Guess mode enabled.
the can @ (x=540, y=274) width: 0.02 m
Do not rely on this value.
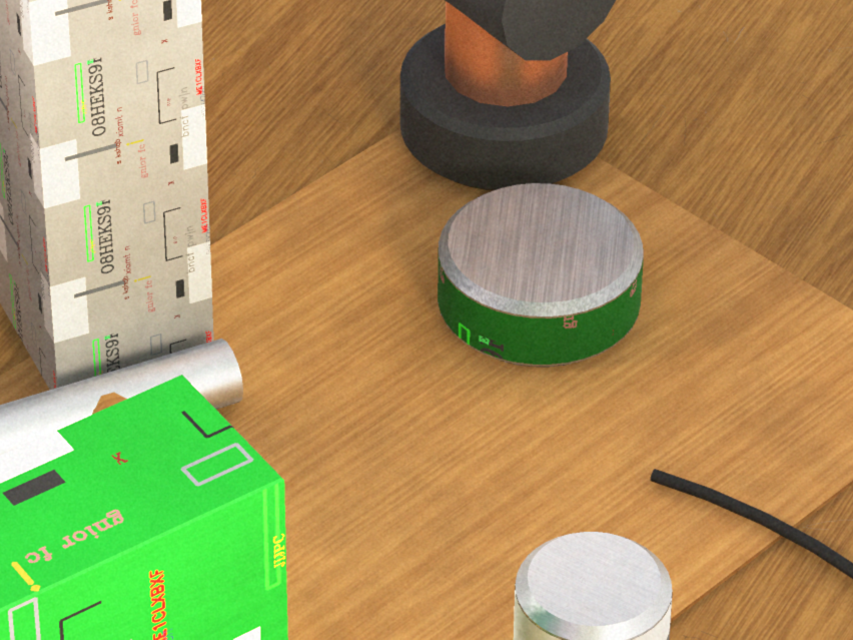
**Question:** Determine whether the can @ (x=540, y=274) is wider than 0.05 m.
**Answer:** yes

